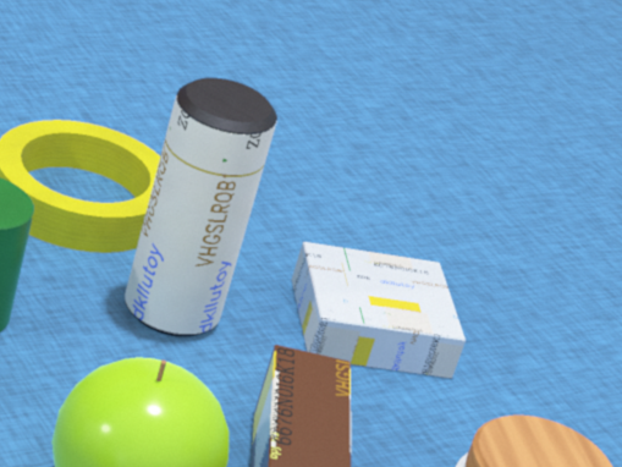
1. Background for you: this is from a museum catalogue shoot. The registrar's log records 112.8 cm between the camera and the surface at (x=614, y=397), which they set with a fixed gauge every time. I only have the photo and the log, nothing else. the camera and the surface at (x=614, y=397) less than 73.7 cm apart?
No
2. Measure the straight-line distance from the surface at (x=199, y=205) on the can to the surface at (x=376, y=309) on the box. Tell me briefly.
Straight line: 12.9 cm.
